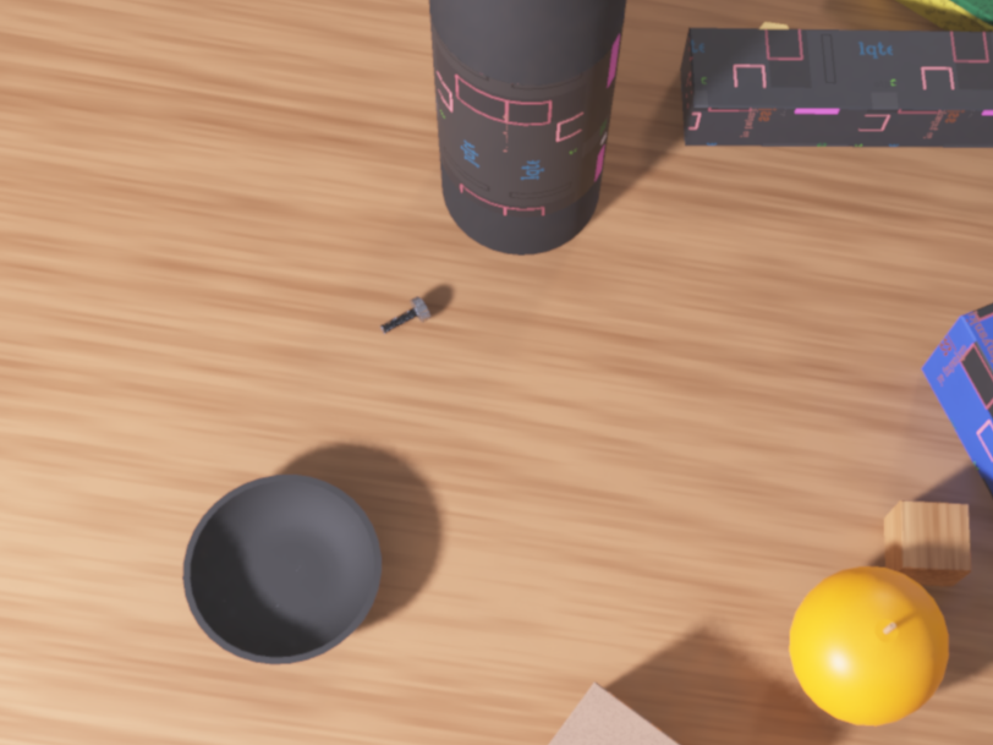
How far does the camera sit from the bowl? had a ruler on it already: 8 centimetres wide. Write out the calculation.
Actual size: about 8.0 cm, as given
Opposite edges: (211, 639), (351, 499)
Apparent size = sqrt((351 - 211)^2 + (639 - 499)^2) = 198 px
Focal length: about 1510 px
Depth = focal length * actual size / apparent size = 1510 * 8.0 / 198 = 61.0 cm
